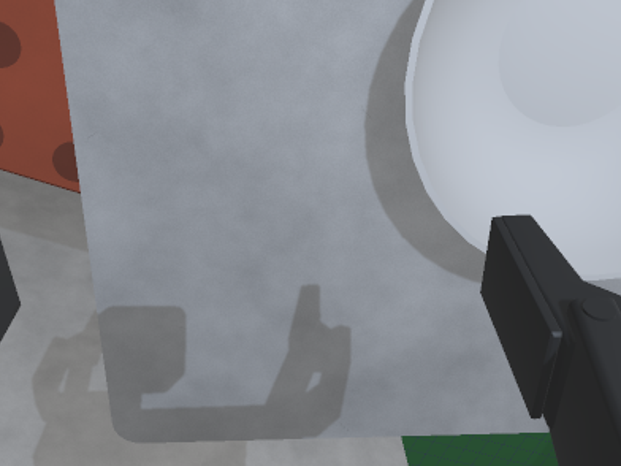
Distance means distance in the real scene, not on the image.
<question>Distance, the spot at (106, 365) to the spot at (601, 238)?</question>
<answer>27 cm</answer>
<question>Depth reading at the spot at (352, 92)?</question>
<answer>29.9 cm</answer>
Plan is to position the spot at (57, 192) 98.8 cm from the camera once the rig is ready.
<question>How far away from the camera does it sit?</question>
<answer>100.8 cm</answer>
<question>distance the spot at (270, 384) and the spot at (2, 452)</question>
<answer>35.2 cm</answer>
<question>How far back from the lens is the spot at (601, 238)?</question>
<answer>30.2 cm</answer>
